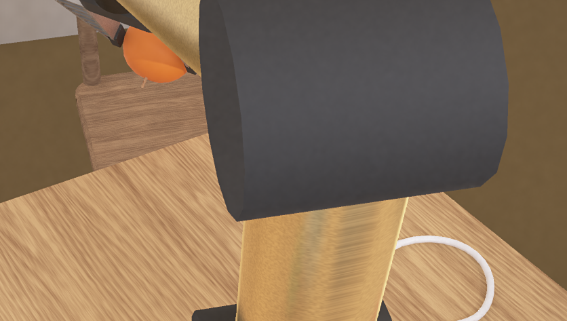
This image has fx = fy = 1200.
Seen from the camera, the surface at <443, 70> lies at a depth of 0.389 m.
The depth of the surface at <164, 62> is 1.016 m.
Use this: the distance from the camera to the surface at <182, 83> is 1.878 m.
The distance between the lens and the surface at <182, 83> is 1.878 m.
